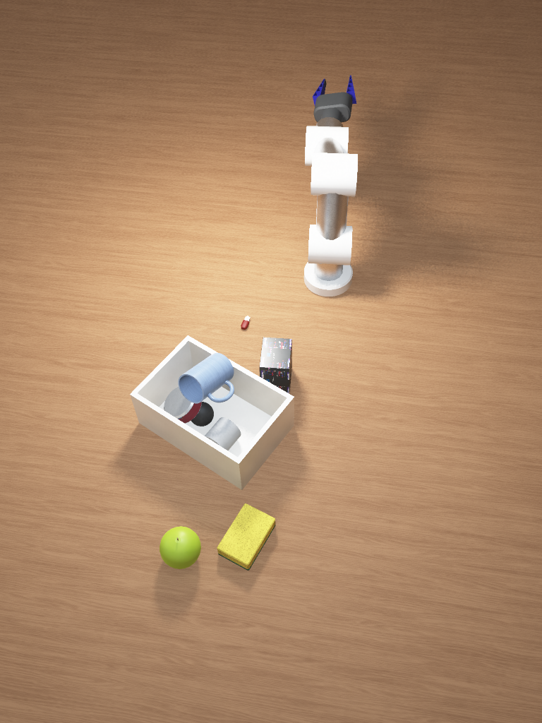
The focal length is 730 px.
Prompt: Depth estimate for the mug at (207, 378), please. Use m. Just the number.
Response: 1.6

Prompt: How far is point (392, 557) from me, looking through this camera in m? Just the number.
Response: 1.5

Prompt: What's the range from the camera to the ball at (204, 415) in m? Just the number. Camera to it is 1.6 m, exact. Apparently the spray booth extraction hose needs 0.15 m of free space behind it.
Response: 1.6

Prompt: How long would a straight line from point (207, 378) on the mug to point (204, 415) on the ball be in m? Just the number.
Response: 0.1

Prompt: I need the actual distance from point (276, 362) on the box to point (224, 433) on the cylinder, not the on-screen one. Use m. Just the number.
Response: 0.2

